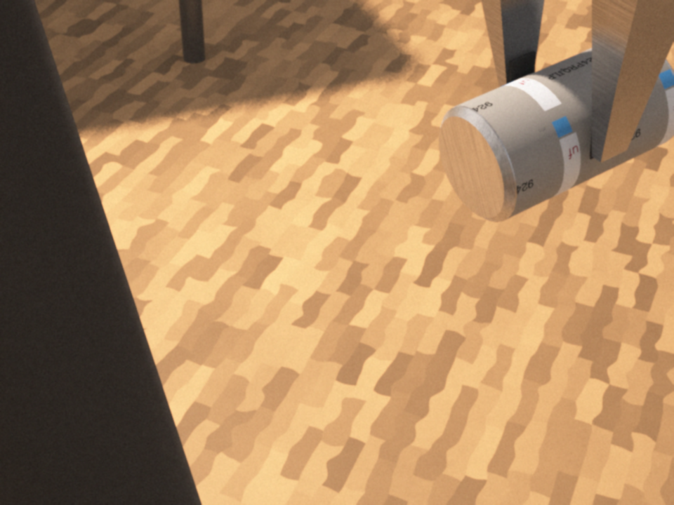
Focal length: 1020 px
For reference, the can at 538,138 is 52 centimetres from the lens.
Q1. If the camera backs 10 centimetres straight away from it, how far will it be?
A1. 62 centimetres

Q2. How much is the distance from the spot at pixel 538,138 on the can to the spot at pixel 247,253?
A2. 50 centimetres

